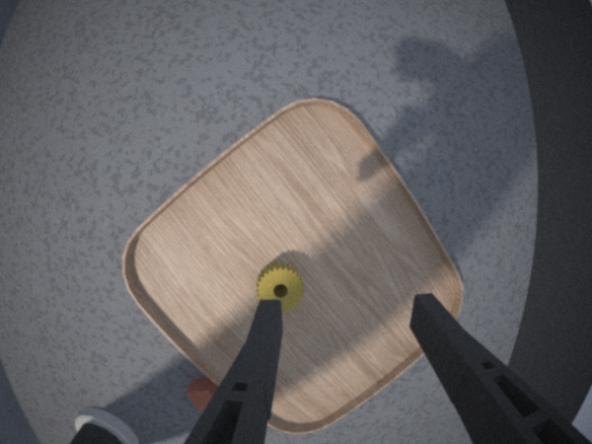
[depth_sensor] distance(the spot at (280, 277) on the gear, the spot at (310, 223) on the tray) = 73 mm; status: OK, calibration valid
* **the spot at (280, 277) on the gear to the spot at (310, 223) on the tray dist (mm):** 73
